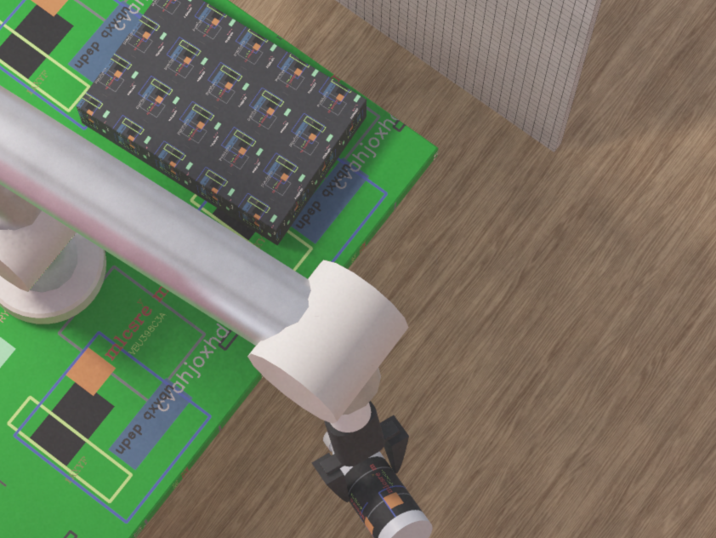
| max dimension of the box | 0.29 m |
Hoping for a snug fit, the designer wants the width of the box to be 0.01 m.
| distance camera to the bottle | 2.24 m |
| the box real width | 0.2 m |
